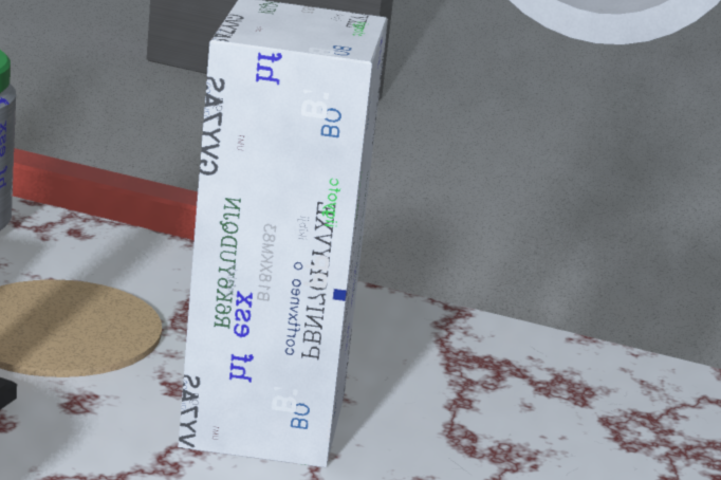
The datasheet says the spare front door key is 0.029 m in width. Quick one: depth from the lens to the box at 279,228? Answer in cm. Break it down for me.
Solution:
True span ≈ 7.3 cm
Edge pixels: (195, 222), (361, 241)
Apparent span = √((361 - 195)² + (241 - 222)²) = 167 px
Focal length ≈ 1760 px
Distance from the camera = focal length × true span / apparent span = 1760 × 7.3 / 167 = 76.9 cm
